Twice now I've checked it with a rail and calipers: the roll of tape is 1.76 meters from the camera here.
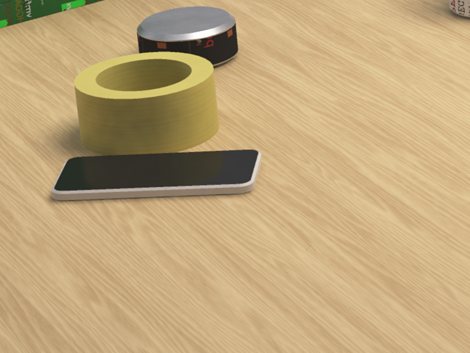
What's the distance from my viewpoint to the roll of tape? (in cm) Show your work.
Distance = 176.0 cm (from the question)
There's nothing to calculate: the depth is 176.0 cm.
